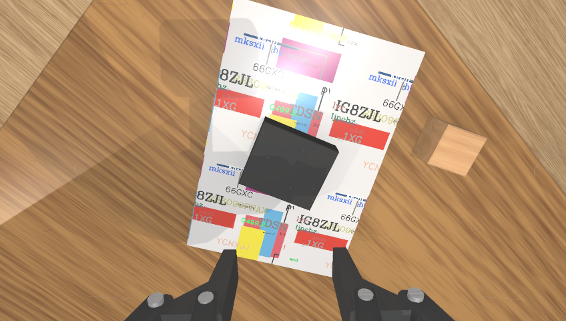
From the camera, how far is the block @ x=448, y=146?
0.265 m

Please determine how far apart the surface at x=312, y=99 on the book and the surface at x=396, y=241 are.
0.185 m

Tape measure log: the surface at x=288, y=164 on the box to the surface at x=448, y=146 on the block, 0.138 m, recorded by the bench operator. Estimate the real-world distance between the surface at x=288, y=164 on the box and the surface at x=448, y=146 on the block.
0.138 m

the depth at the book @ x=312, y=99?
0.278 m

